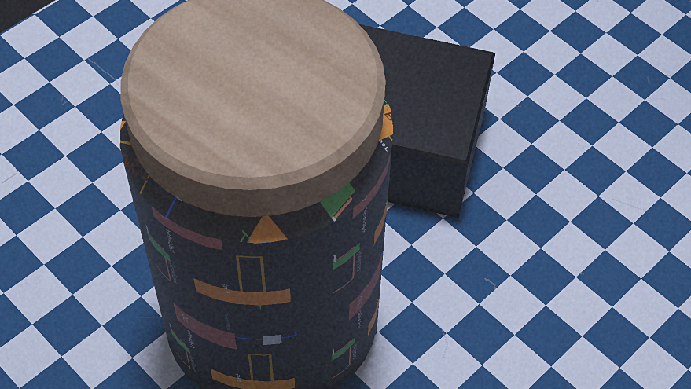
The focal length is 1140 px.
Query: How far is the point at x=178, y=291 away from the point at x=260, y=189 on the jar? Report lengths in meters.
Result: 0.06 m
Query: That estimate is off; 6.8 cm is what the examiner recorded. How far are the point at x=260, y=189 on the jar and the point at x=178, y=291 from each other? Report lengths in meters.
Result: 0.068 m
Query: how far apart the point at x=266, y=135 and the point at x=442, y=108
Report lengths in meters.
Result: 0.149 m
